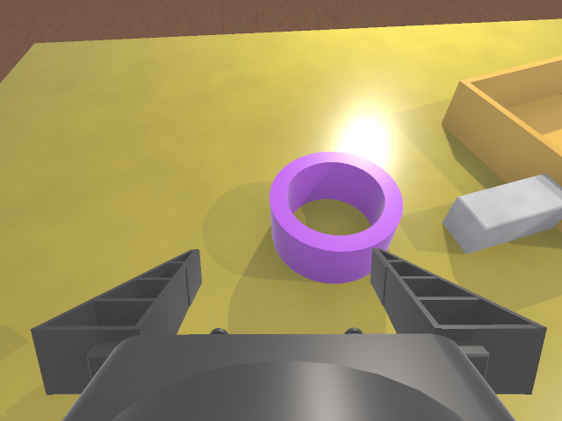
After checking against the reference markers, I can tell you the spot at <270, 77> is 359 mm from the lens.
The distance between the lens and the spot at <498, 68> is 362 mm.
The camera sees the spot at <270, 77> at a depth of 359 mm.
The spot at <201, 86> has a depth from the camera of 351 mm.
